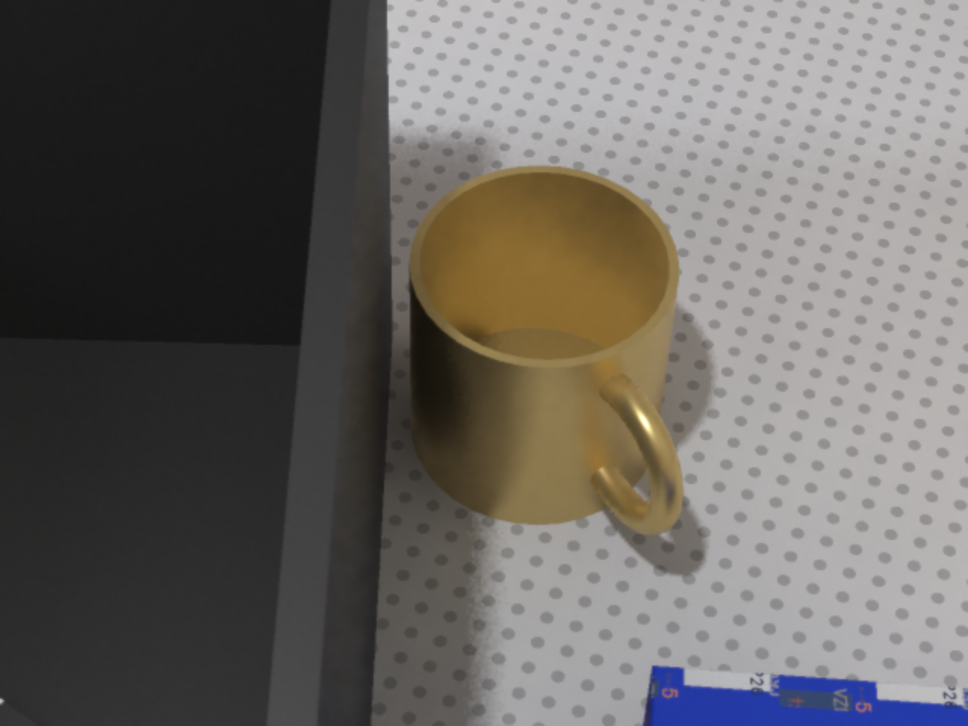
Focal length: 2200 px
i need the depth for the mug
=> 0.74 m
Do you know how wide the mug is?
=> 0.08 m
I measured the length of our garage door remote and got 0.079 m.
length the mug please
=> 0.114 m
